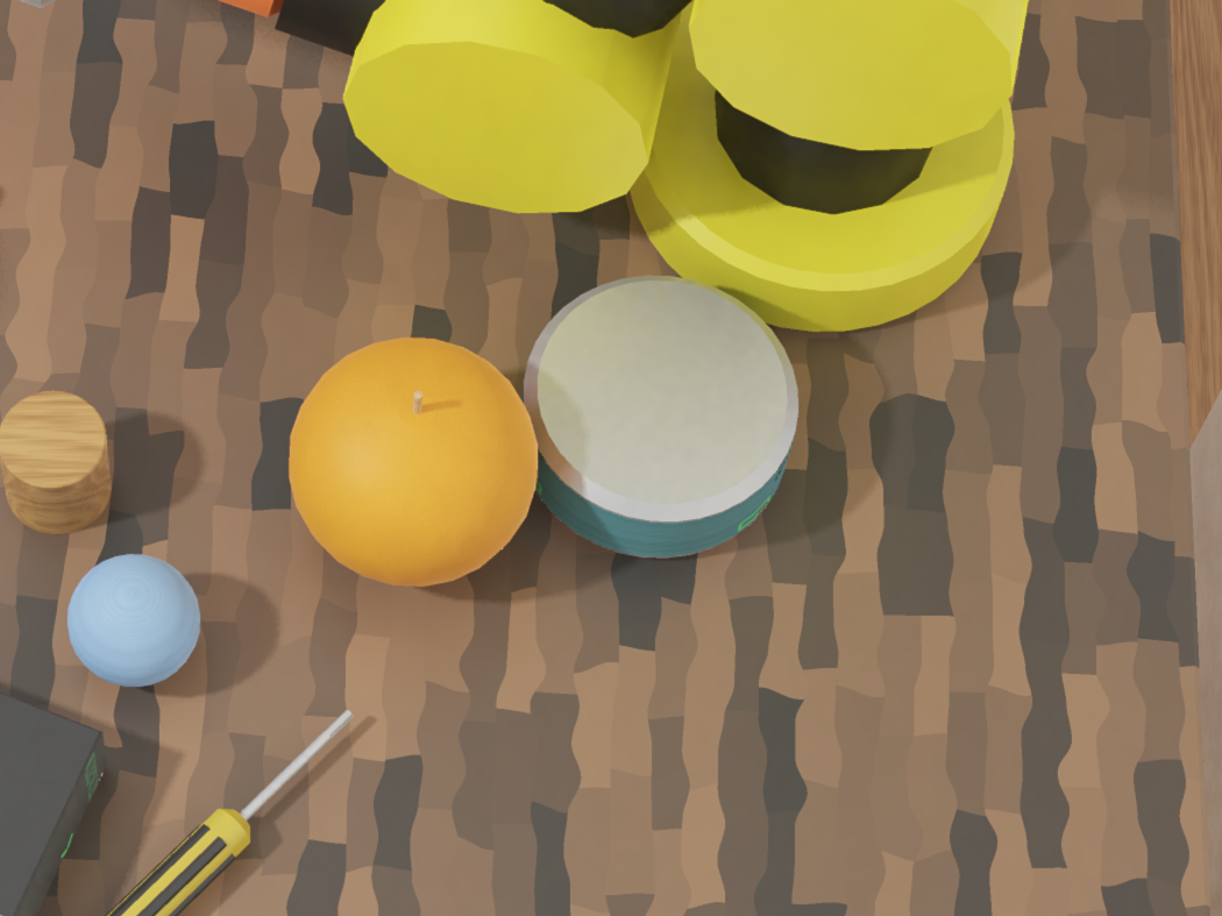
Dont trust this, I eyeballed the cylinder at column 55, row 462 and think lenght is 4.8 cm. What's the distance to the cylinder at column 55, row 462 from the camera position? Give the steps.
True size ≈ 4.5 cm
Opposite edges: (46, 391), (61, 533)
Apparent size = √((61 − 46)² + (533 − 391)²) = 143 px
Focal length ≈ 3520 px
Depth = focal length × true size / apparent size = 3520 × 4.5 / 143 = 110.8 cm
